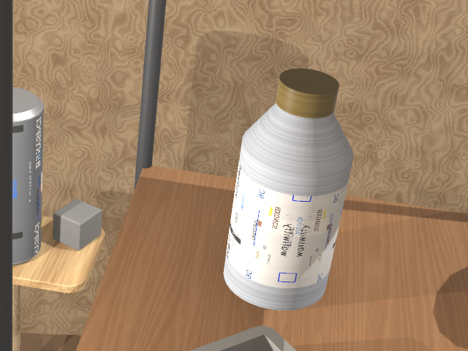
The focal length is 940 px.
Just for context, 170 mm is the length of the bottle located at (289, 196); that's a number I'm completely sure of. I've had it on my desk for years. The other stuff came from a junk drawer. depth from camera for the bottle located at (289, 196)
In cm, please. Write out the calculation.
True span ≈ 17.0 cm (as stated)
Endpoints: (273, 309), (309, 69)
Span in pixels = sqrt((309 - 273)^2 + (309 - 69)^2) = 243 px
Depth = focal length * true span / span in pixels = 940 * 17.0 / 243 = 65.8 cm
